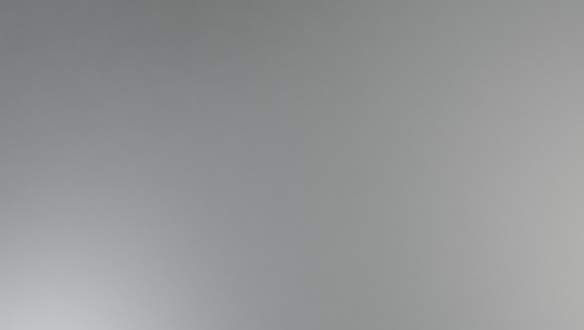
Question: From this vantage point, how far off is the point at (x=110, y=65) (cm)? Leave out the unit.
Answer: 21.2

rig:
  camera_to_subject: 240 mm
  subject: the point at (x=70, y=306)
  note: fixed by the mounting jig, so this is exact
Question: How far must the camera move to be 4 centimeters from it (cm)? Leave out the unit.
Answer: 20

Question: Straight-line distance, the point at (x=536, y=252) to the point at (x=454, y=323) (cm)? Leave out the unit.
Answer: 2.6

